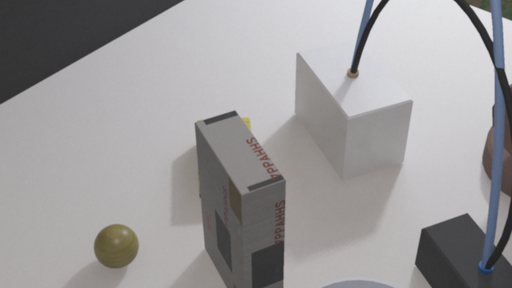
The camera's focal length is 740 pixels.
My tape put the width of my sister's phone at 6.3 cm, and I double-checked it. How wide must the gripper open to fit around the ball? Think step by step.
Distance ≈ 70.7 cm
Edges: (93, 246), (139, 246)
Size in the image = 139 − 93 = 46 px
True size = distance × size in the image / focal length = 70.7 × 46 / 740 = 4.4 cm
